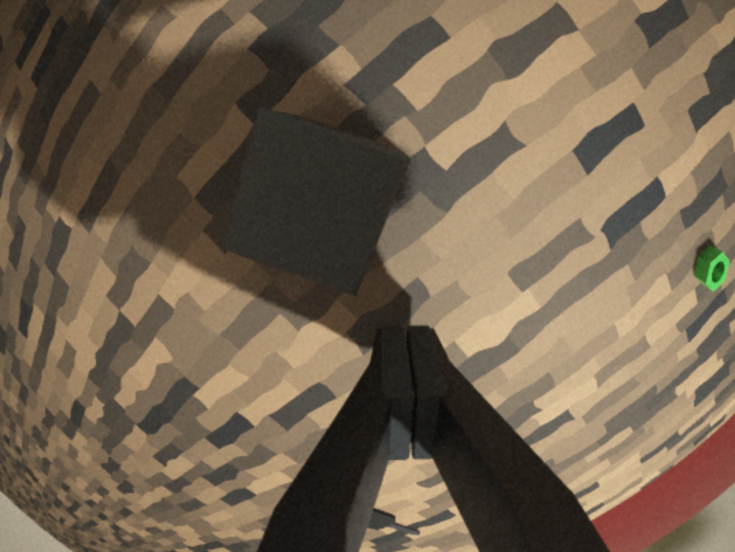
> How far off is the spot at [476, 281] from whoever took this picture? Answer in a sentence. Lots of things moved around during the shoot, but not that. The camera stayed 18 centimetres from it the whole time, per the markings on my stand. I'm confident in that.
In camera coordinates, the spot at [476, 281] has a depth of 18 centimetres.
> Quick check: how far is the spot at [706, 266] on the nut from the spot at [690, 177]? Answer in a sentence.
A straight line from the spot at [706, 266] on the nut to the spot at [690, 177] would be 6.2 centimetres long.
